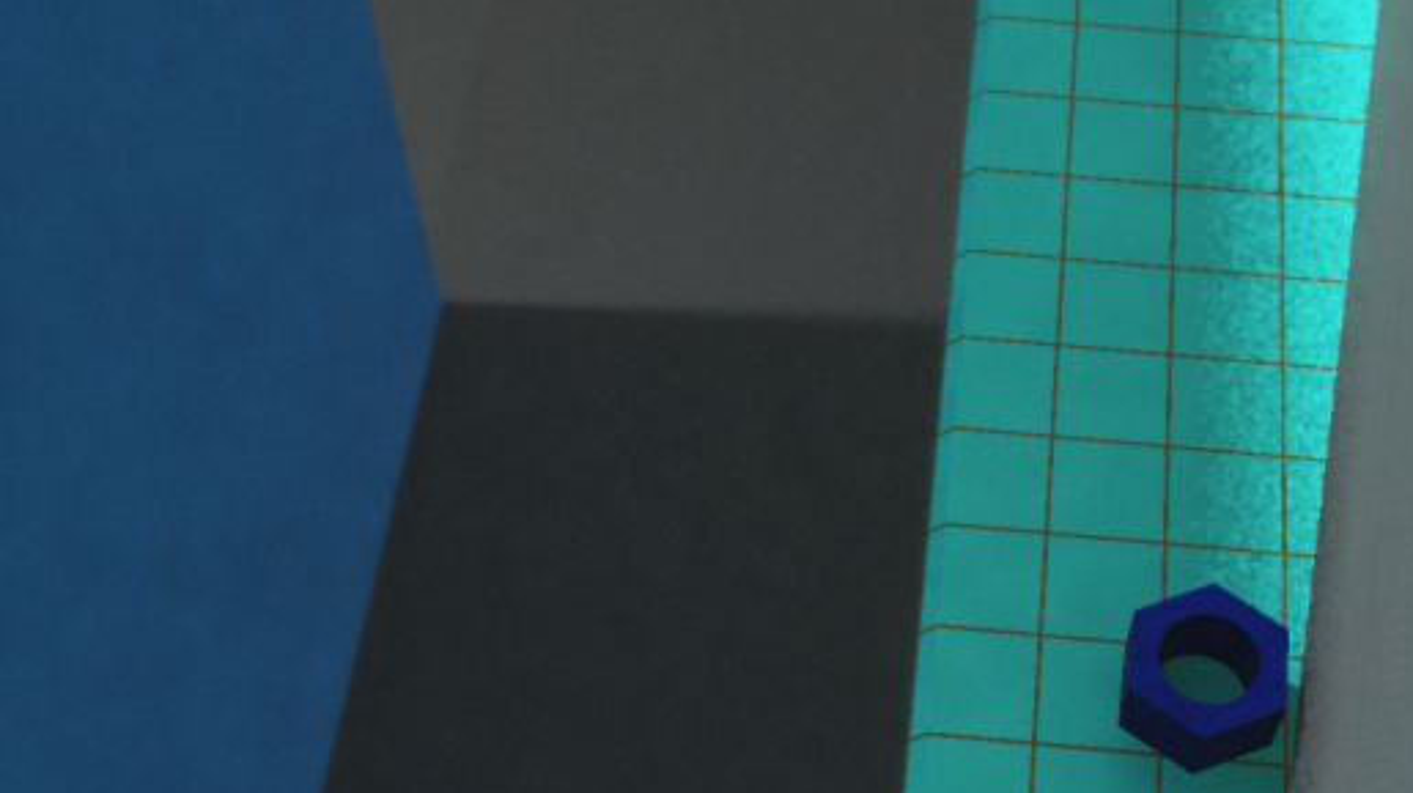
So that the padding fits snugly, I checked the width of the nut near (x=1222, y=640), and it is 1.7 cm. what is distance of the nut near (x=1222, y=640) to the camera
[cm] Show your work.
Physical size ≈ 1.7 cm (your figure)
Edges: (1122, 671), (1286, 684)
Apparent size = √((1286 − 1122)² + (684 − 671)²) = 165 px
Focal length ≈ 2090 px
Distance = focal length × physical size ÷ apparent size = 2090 × 1.7 ÷ 165 = 21.5 cm
